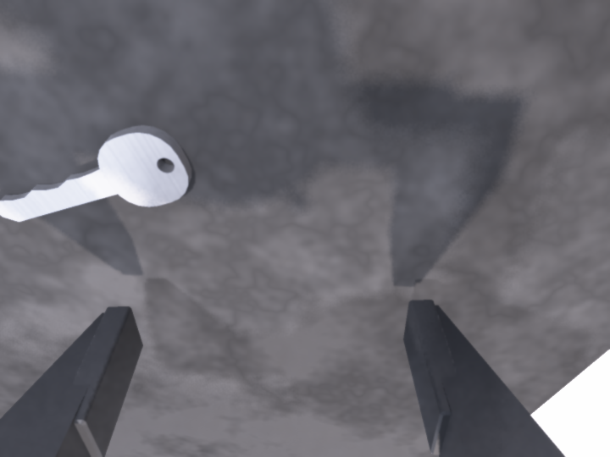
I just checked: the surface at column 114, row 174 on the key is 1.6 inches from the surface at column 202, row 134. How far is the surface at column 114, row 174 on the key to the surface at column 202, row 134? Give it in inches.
1.6 inches

